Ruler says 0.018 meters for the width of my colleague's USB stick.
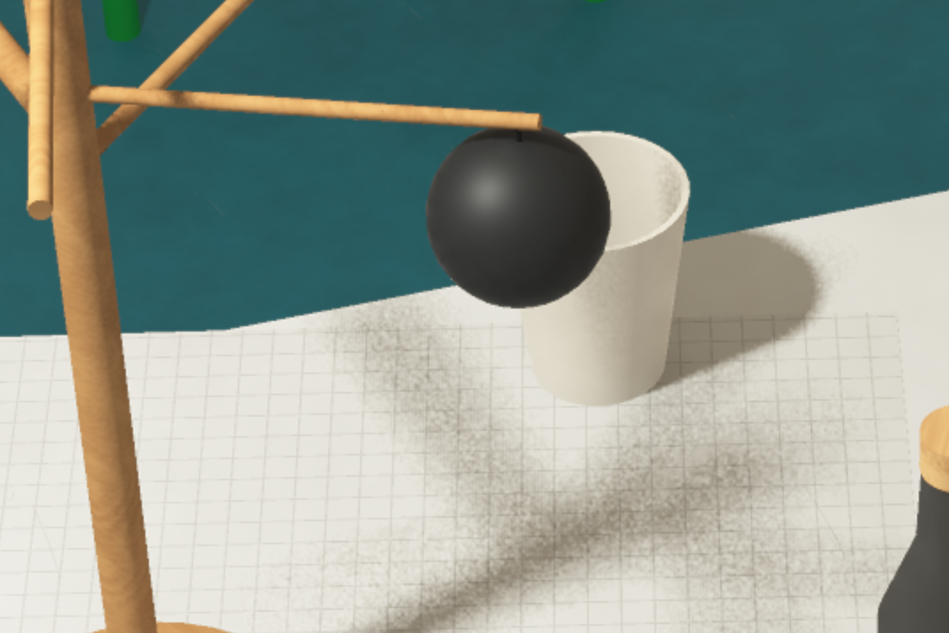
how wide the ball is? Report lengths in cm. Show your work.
Depth ≈ 172.1 cm
Edge pixels: (426, 220), (609, 214)
Size in the image = √((609 - 426)² + (220 - 214)²) = 183 px
Focal length ≈ 4830 px
True size = depth · size in the image / focal length = 172.1 · 183 / 4830 = 6.5 cm
